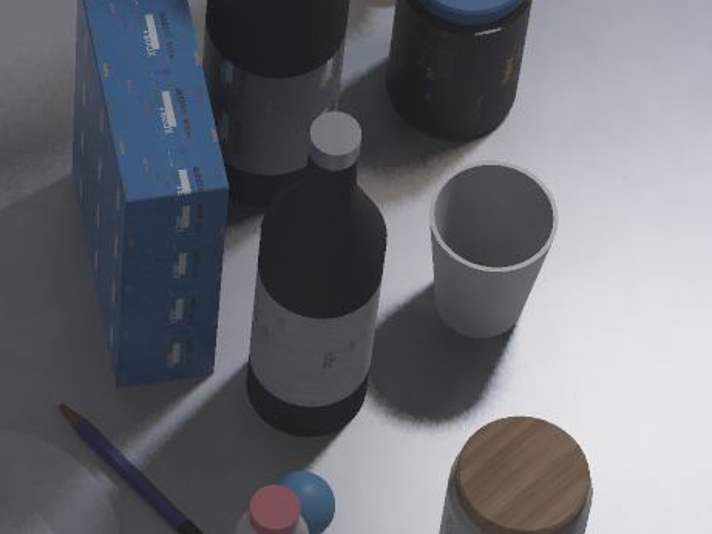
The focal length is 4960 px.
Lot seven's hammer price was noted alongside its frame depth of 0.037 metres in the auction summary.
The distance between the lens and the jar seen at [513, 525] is 2.94 metres.
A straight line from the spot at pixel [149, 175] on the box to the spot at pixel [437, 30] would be 0.27 metres long.
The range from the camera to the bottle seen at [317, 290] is 2.96 metres.
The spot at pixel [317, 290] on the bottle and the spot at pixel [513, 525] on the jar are 0.18 metres apart.
